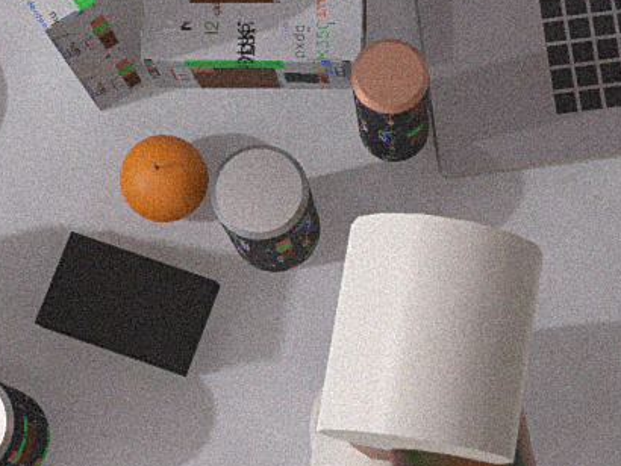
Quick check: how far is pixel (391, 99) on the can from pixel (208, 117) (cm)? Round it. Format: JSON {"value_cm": 20}
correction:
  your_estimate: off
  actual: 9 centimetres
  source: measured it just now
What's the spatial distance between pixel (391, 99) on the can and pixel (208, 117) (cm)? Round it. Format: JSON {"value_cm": 9}
